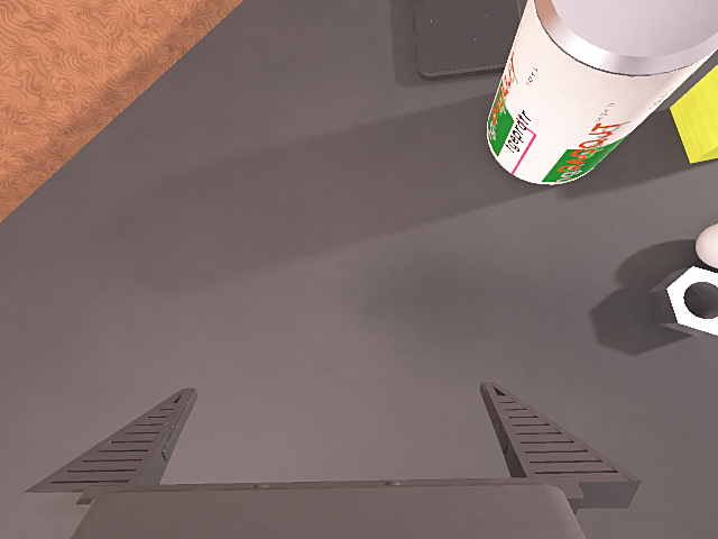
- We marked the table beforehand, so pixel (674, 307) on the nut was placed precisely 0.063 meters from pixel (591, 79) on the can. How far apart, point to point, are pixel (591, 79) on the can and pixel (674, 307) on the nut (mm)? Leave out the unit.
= 63
